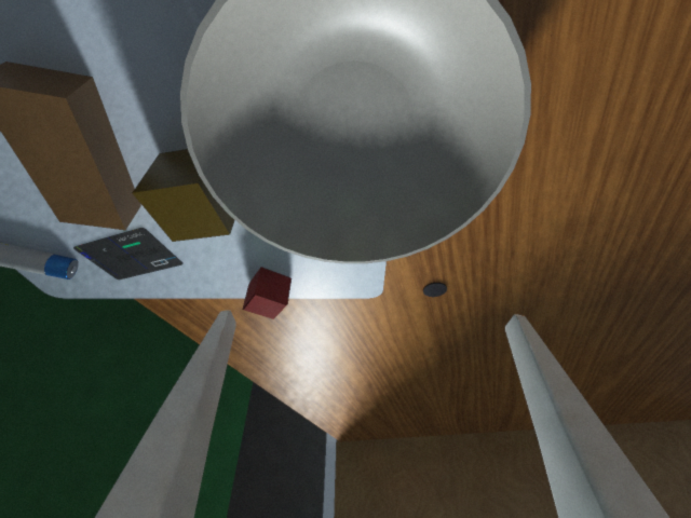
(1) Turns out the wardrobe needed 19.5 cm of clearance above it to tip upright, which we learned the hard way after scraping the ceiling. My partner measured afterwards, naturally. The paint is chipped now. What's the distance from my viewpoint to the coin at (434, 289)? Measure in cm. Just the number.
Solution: 35.8
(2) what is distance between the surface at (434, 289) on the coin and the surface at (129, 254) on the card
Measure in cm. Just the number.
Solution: 31
